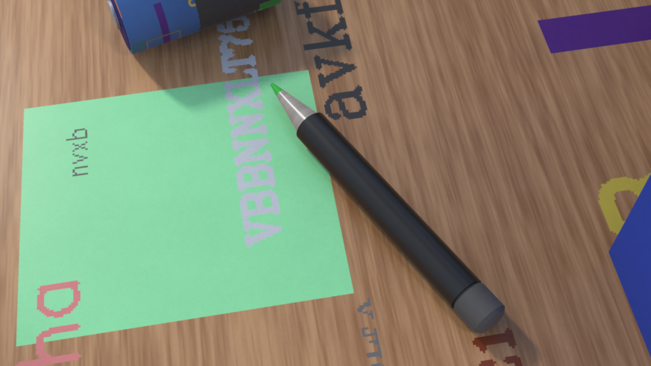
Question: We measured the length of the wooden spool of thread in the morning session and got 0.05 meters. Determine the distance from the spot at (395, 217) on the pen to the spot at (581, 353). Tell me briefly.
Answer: Around 0.058 meters.

